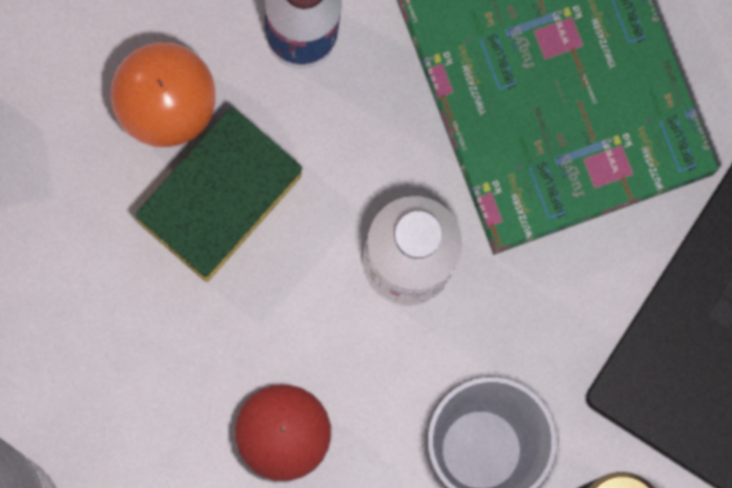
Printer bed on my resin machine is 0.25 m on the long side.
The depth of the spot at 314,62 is 1.94 m.
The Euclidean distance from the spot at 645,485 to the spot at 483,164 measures 0.27 m.
